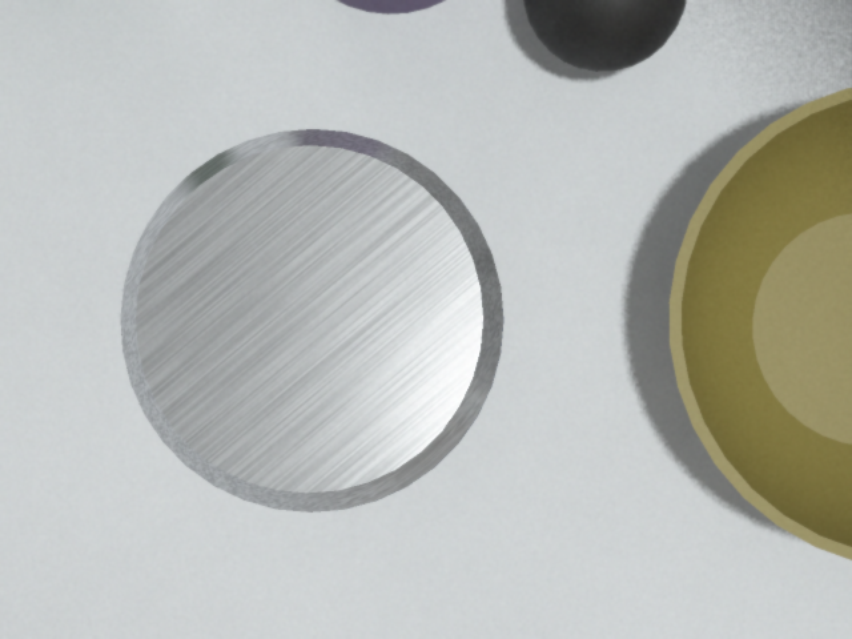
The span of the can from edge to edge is 2.9 inches.
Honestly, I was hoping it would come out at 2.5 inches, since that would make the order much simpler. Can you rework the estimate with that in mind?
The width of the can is 2.9 inches.
